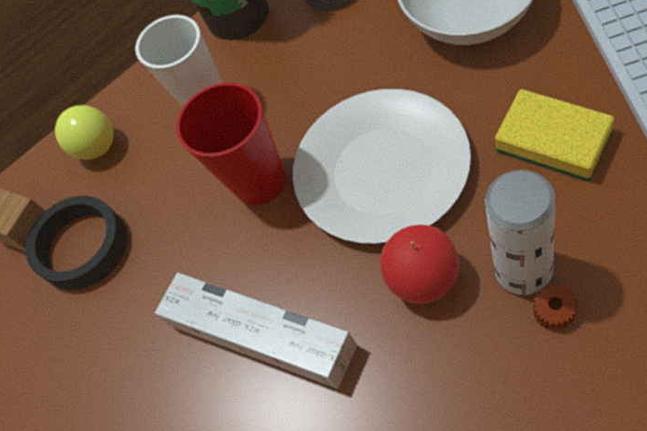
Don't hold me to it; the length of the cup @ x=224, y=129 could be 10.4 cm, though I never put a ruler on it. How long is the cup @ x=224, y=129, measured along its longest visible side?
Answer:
12.1 cm.
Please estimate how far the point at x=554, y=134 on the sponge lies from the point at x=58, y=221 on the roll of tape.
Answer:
51.4 cm.
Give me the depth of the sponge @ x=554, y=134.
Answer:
71.3 cm.
